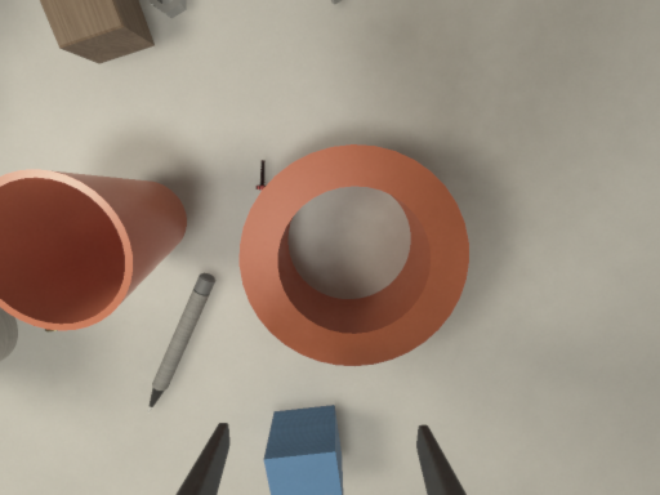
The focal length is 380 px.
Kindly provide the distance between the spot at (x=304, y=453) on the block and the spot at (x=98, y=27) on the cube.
24.6 cm.
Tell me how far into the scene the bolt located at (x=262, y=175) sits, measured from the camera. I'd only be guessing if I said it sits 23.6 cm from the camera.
21.9 cm.
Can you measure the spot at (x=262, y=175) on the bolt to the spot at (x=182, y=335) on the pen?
11.3 cm.
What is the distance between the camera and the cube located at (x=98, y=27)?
17.5 cm.
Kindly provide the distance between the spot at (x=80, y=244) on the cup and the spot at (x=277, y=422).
16.2 cm.
